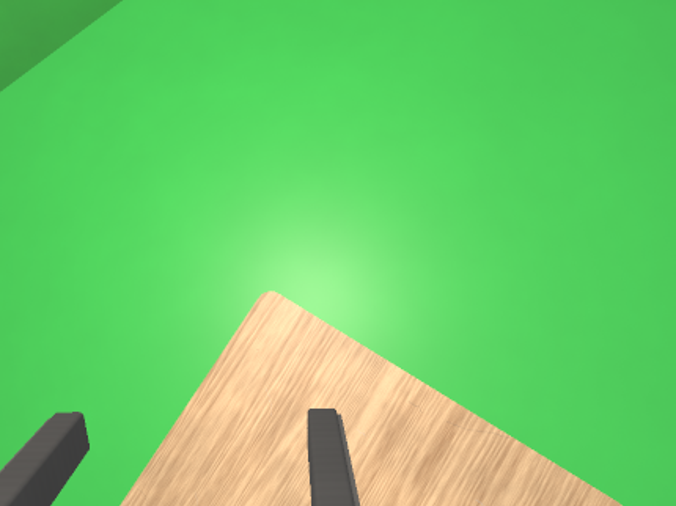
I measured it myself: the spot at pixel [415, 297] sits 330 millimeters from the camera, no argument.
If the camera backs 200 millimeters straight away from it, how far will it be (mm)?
530 millimeters
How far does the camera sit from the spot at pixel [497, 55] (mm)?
399 millimeters
